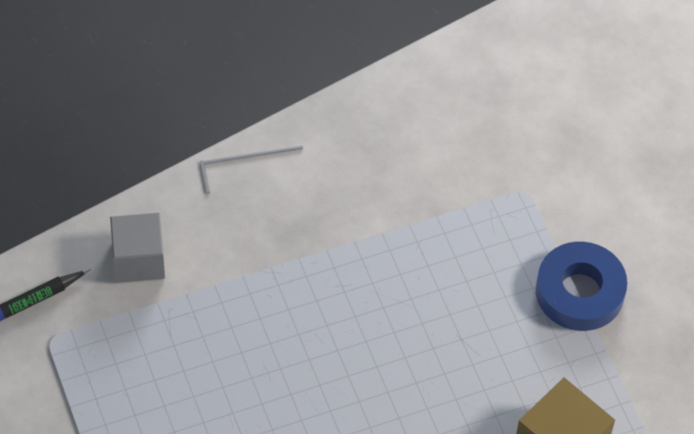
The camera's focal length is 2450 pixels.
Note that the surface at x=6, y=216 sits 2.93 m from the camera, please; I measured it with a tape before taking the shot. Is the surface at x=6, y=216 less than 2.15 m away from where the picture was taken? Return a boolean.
False
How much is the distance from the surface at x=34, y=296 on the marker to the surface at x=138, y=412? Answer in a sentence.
As the crow flies, the surface at x=34, y=296 on the marker to the surface at x=138, y=412 is 0.13 m.
